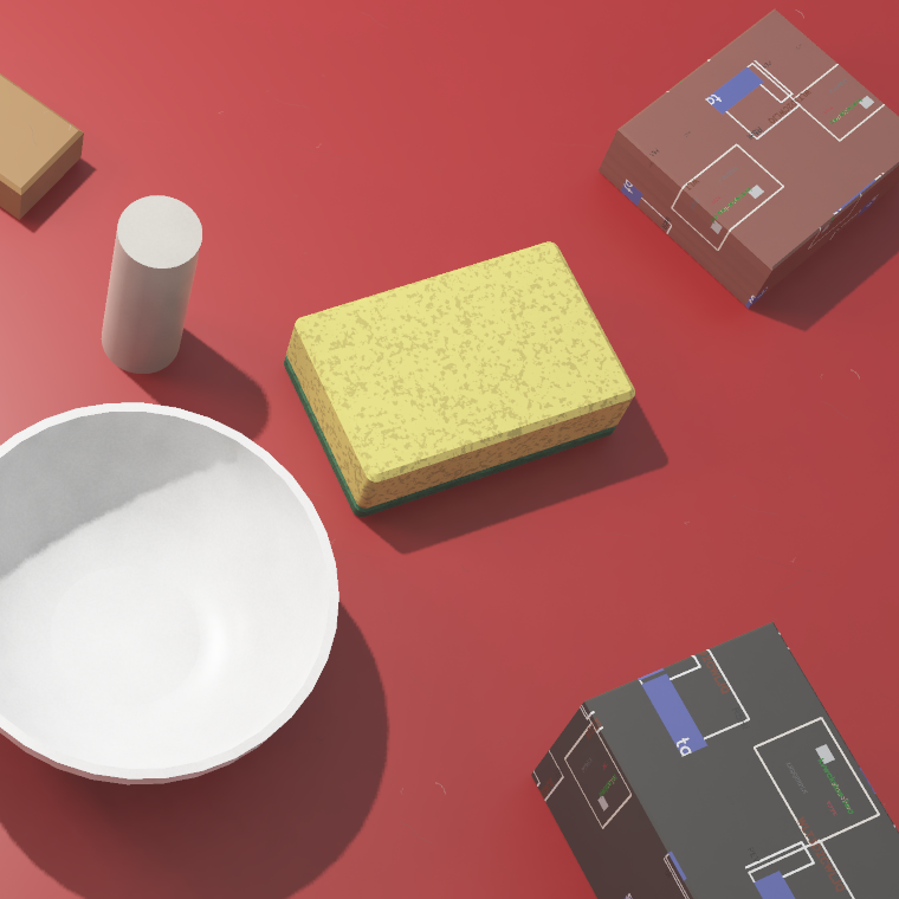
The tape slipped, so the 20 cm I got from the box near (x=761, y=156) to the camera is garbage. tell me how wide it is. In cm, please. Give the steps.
Distance ≈ 82.9 cm
Endpoints: (678, 242), (840, 66)
Span in the image = √((840 - 678)² + (242 - 66)²) = 239 px
Focal length ≈ 2340 px
Real span = distance · span in the image / focal length = 82.9 · 239 / 2340 = 8.5 cm
